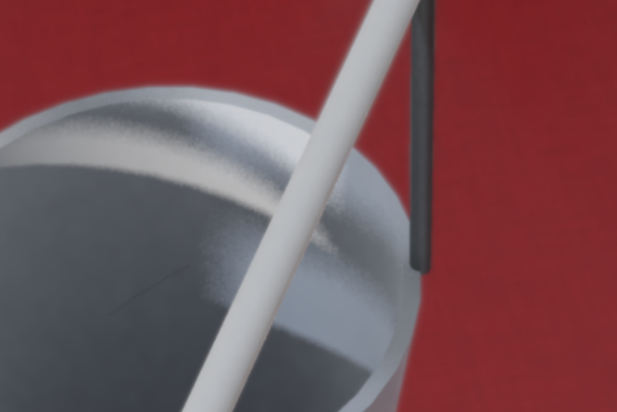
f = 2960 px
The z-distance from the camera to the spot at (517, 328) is 197.9 cm.
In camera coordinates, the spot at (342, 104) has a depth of 42.3 cm.
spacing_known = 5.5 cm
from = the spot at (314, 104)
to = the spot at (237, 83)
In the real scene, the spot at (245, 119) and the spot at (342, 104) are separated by 9.6 cm, point to point.
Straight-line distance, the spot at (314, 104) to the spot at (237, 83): 5.5 cm.
